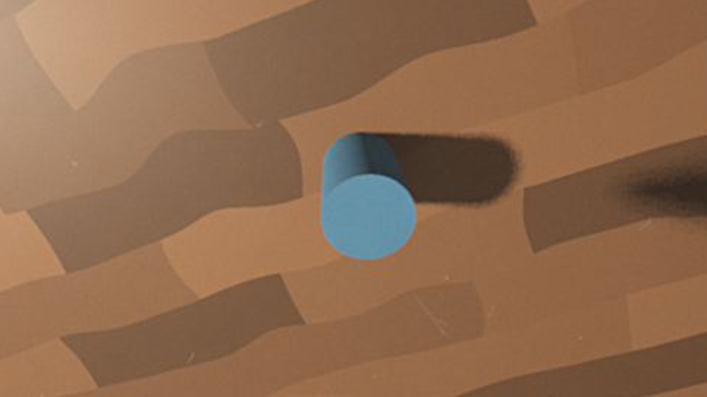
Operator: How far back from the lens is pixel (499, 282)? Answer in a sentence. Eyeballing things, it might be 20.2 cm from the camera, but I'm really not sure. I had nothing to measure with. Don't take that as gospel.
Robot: Measured from the camera, pixel (499, 282) is 26.7 cm away.
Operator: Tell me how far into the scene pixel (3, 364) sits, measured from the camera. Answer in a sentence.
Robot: In camera coordinates, pixel (3, 364) has a depth of 27.7 cm.
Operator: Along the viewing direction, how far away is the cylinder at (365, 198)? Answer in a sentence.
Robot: The depth of the cylinder at (365, 198) is 17.7 cm.
